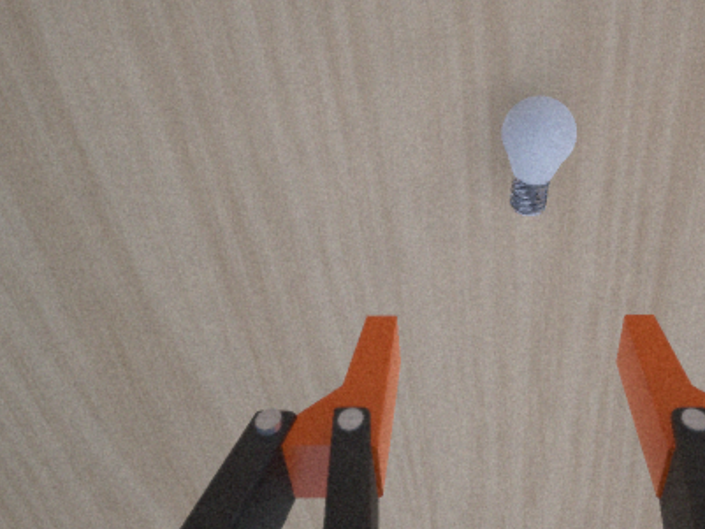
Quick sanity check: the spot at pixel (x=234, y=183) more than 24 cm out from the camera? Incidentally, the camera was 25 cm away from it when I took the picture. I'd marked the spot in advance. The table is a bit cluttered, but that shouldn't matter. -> yep
